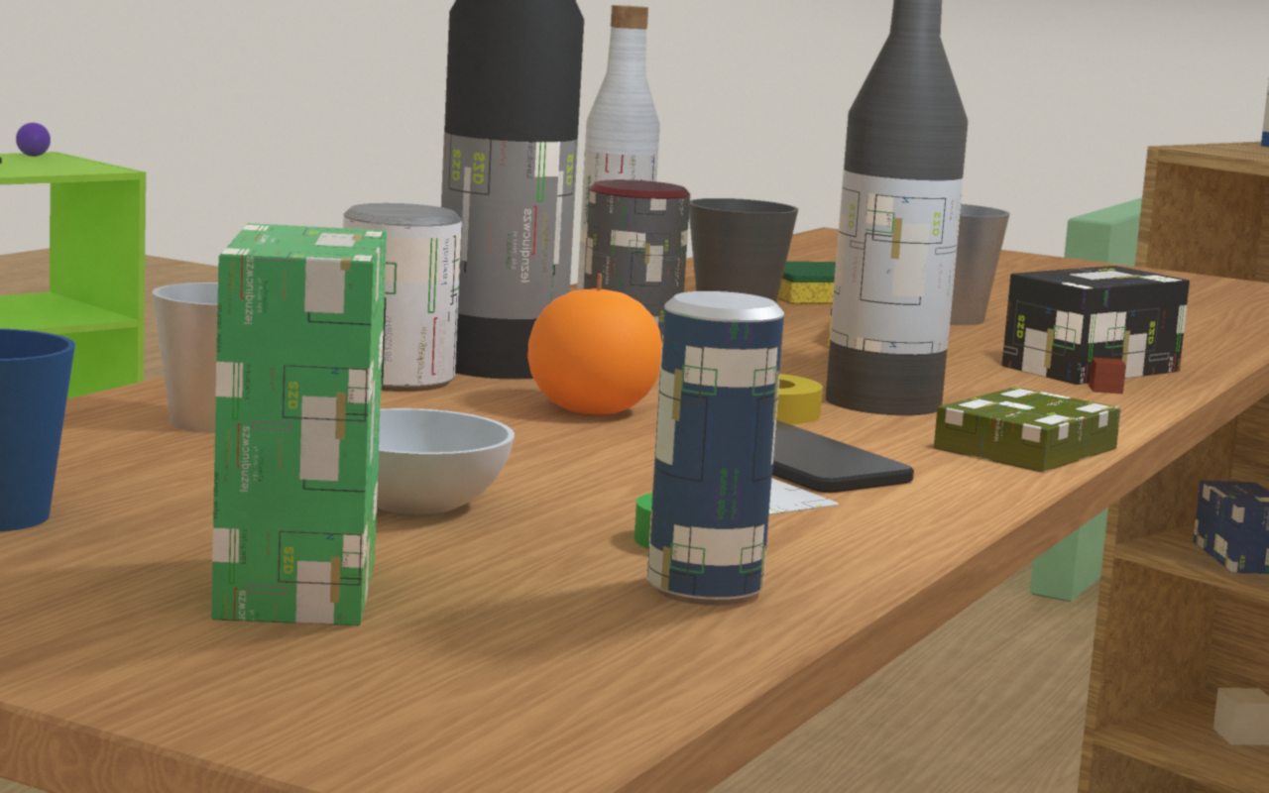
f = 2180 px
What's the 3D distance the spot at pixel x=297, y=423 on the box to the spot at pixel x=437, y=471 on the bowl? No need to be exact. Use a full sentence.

The 3D distance between the spot at pixel x=297, y=423 on the box and the spot at pixel x=437, y=471 on the bowl comes to 17cm.

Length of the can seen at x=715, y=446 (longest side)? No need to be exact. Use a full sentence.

The longest visible dimension of the can seen at x=715, y=446 is 14cm.

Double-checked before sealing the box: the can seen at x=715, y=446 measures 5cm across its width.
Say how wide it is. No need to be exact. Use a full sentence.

The width of the can seen at x=715, y=446 is 5cm.

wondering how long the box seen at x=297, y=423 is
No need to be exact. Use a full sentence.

The span of the box seen at x=297, y=423 along its longest direction is 16cm.

